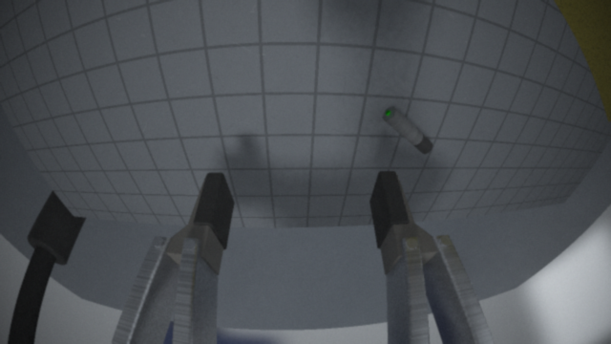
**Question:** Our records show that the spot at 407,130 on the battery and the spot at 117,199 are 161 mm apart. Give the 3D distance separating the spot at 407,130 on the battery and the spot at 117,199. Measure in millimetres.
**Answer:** 161 mm

